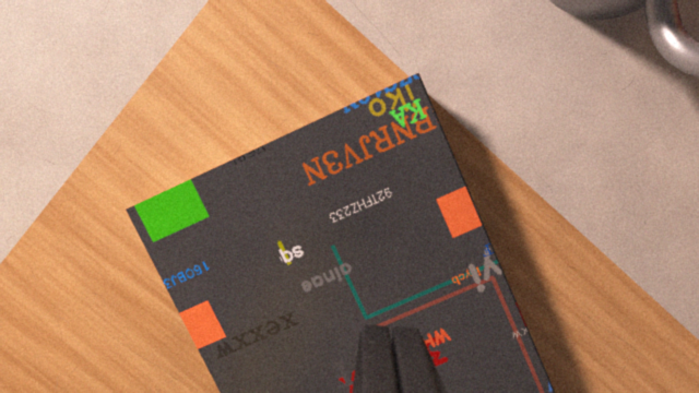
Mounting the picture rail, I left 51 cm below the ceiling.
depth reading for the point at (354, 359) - 16.7 cm
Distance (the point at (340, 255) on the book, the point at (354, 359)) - 4.6 cm
